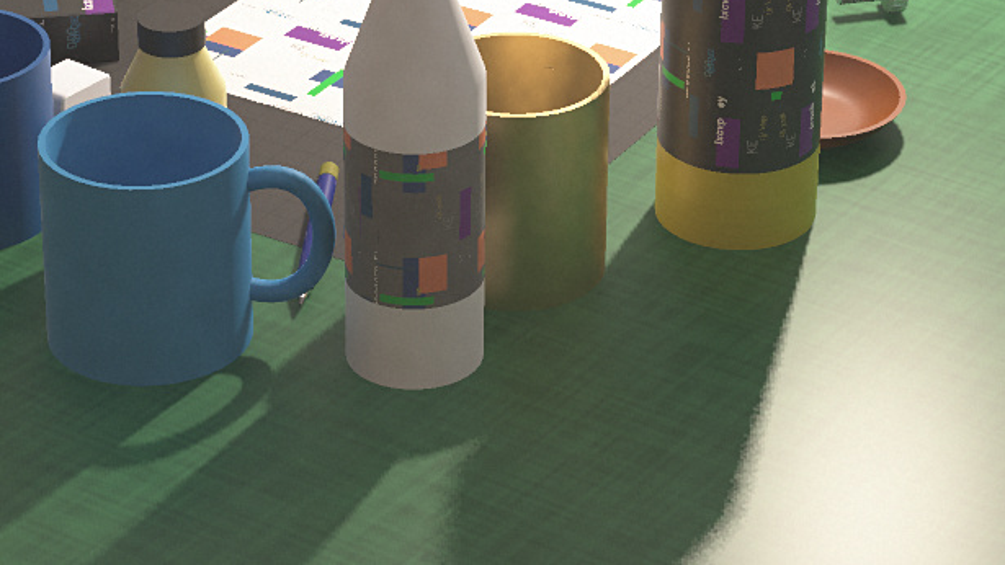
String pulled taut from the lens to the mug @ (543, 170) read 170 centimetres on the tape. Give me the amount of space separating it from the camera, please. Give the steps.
Distance ≈ 170.0 cm (from the question)
No estimate is needed, so the answer is 170.0 cm.
